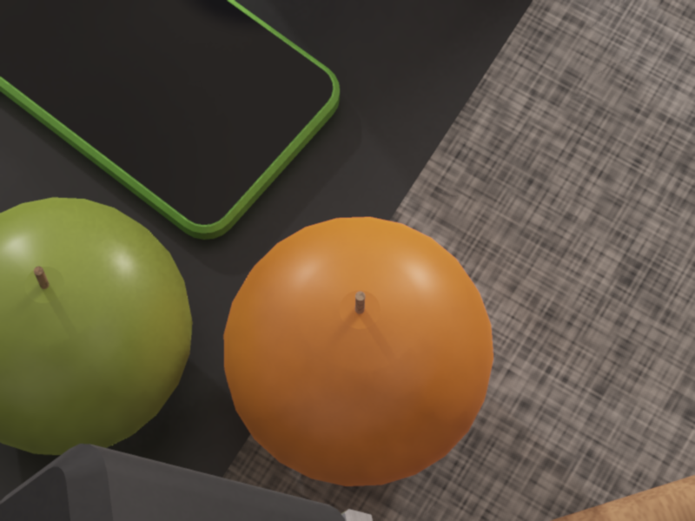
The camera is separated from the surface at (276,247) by 0.488 meters.
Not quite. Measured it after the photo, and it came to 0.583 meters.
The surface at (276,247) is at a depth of 0.583 meters.
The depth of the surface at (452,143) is 0.663 meters.
